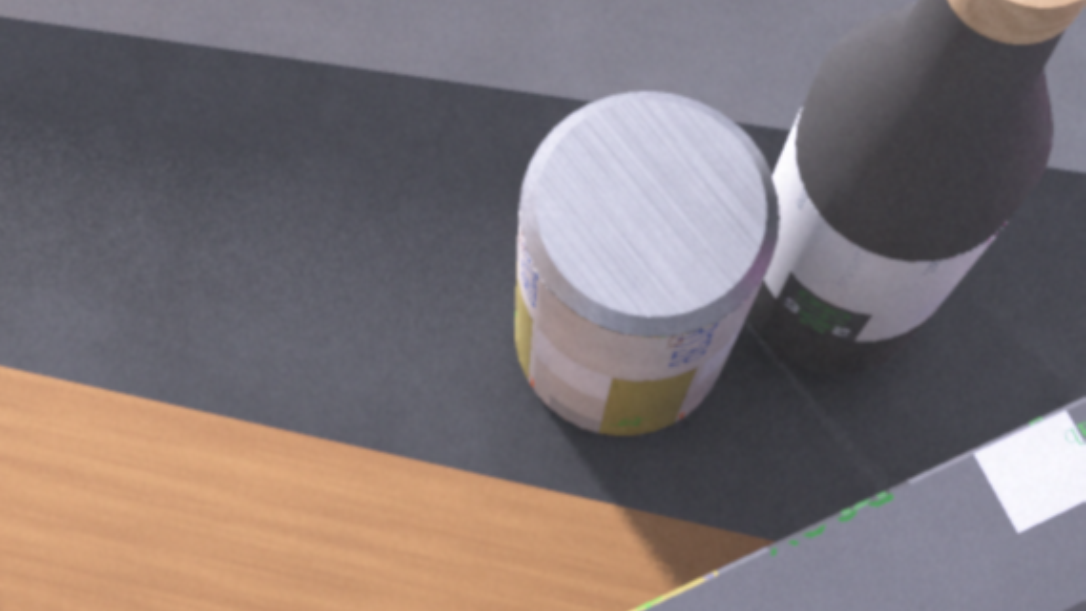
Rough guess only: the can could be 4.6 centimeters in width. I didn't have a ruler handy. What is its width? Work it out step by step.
Distance ≈ 46.0 cm
Opposite edges: (517, 258), (765, 269)
Span in pixels = √((765 − 517)² + (269 − 258)²) = 248 px
Focal length ≈ 1820 px
Actual span = distance × span in pixels / focal length = 46.0 × 248 / 1820 = 6.3 cm
